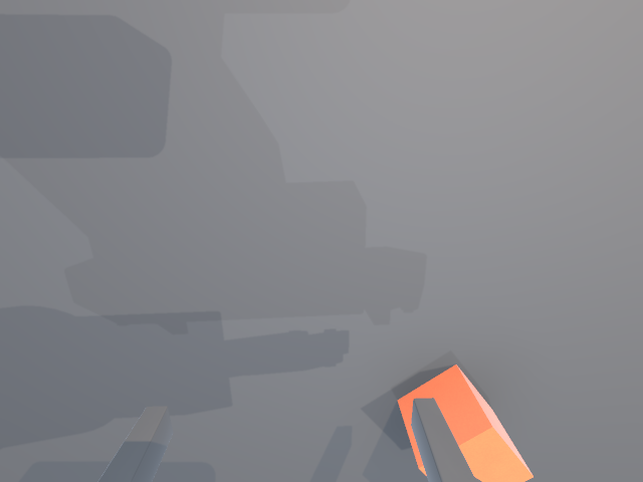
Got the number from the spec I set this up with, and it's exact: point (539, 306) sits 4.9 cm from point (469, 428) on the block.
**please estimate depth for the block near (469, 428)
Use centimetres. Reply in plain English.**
The range from the camera to the block near (469, 428) is 11.3 centimetres.

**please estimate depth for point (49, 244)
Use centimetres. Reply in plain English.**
The z-distance from the camera to point (49, 244) is 11.2 centimetres.

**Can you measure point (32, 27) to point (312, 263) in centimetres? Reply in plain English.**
The direct distance between point (32, 27) and point (312, 263) works out to 9.7 centimetres.

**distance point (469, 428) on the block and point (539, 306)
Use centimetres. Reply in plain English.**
Measured in 3D, the distance from point (469, 428) on the block to point (539, 306) is 4.9 centimetres.

